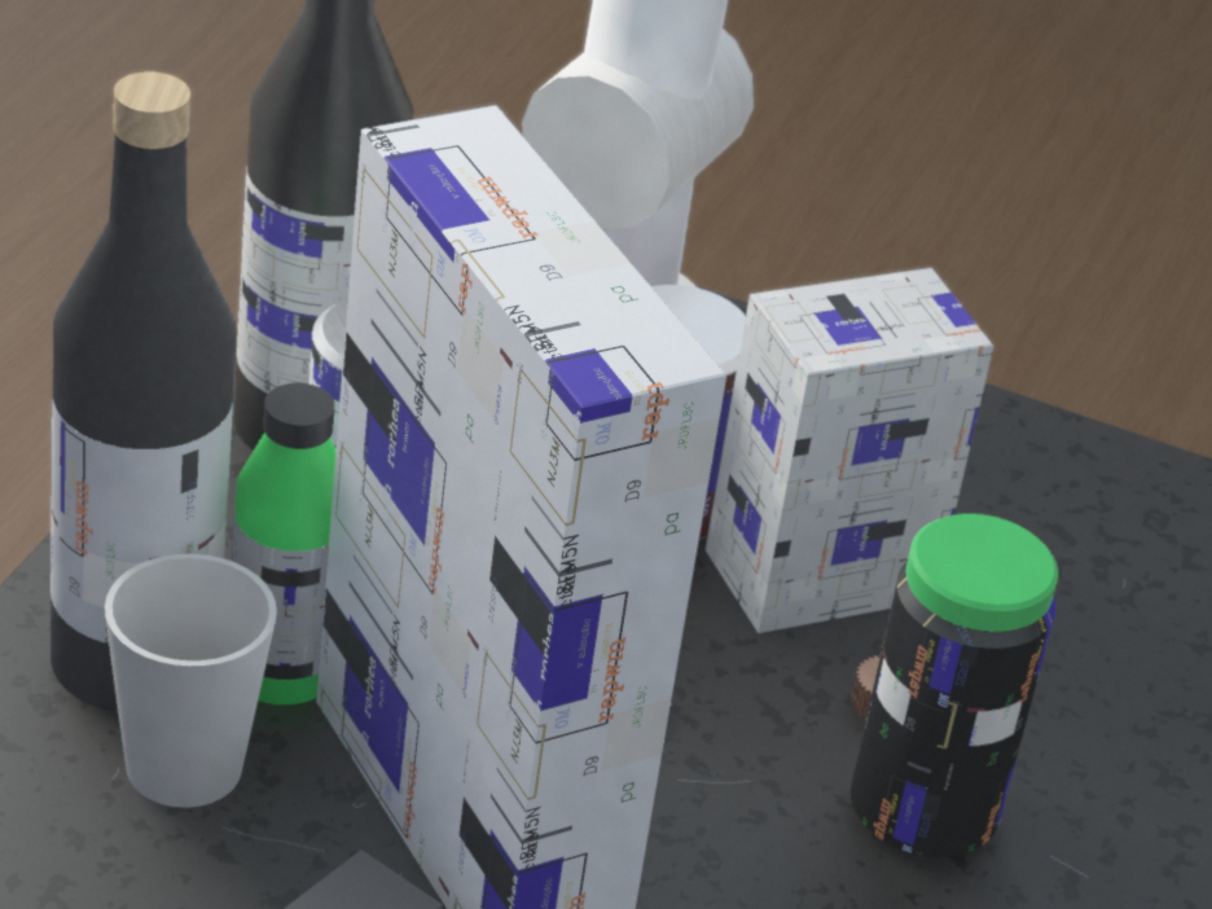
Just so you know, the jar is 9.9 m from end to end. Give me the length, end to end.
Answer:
Roughly 0.16 m. The 9.9 m figure must have the wrong number or unit.
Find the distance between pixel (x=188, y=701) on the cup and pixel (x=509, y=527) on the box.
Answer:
Approximately 0.2 m
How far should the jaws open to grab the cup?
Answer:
Approximately 0.06 m
